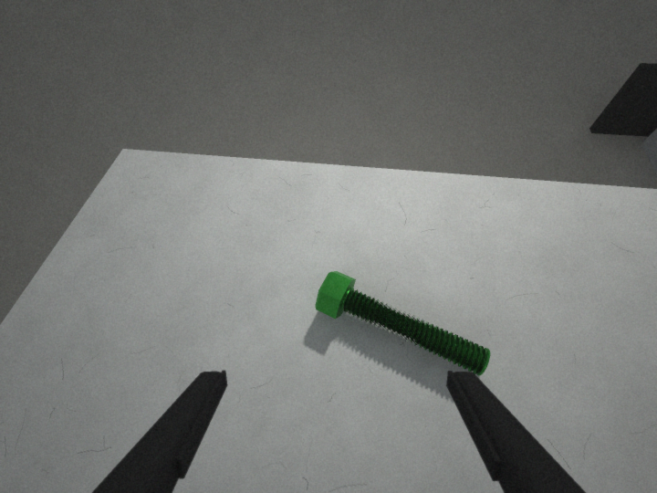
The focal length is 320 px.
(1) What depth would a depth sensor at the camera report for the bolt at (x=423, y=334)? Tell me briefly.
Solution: Estimated at 22 centimeters.
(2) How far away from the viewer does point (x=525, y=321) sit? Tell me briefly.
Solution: Roughly 24 centimeters from the viewpoint.
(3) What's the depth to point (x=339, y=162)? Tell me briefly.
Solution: About 156 centimeters.
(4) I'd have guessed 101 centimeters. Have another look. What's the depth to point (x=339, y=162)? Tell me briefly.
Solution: About 156 centimeters.
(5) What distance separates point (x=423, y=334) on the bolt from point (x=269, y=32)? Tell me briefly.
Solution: About 264 centimeters apart.
